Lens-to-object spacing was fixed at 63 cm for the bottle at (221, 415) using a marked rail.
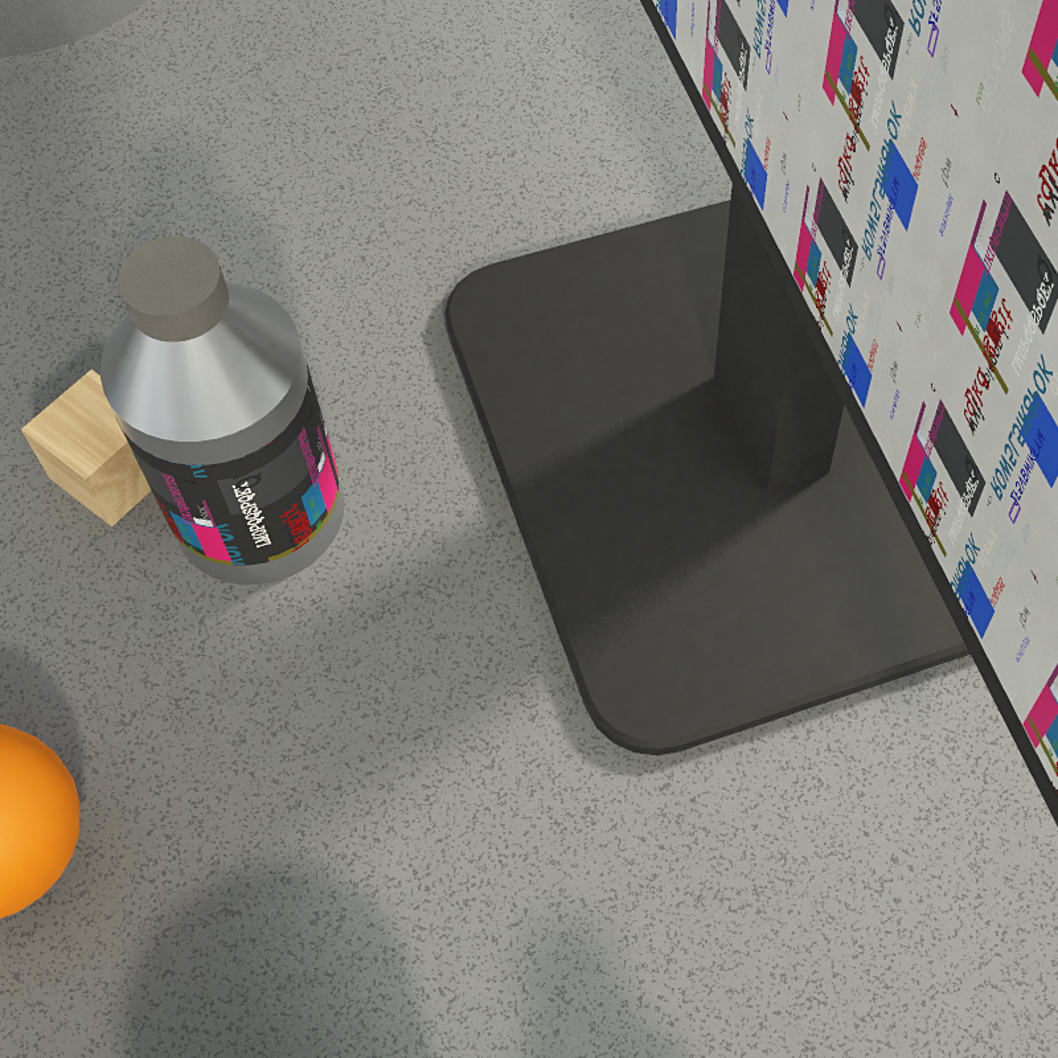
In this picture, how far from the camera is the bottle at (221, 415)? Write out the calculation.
Depth = 63.0 cm (your figure)
No estimate is needed, so the answer is 63.0 cm.
